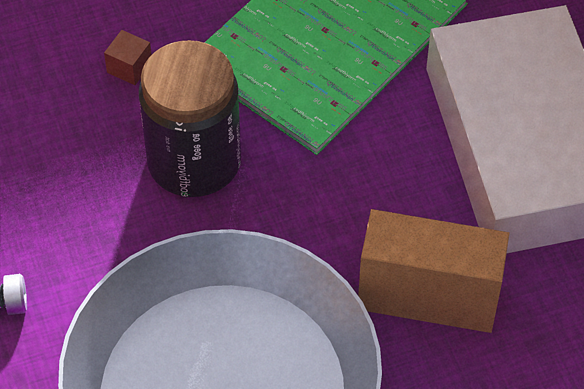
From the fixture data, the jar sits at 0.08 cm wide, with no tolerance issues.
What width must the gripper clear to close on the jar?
It looks closer to 0.08 metres, so I'd double-check that 0.08 cm.
